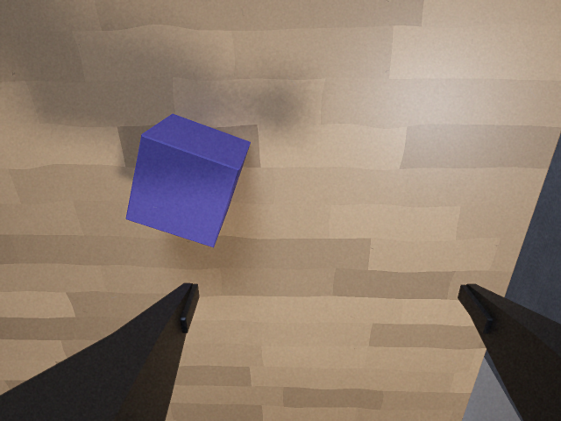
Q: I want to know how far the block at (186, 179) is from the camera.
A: 0.194 m
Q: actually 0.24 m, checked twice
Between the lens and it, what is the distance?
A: 0.24 m
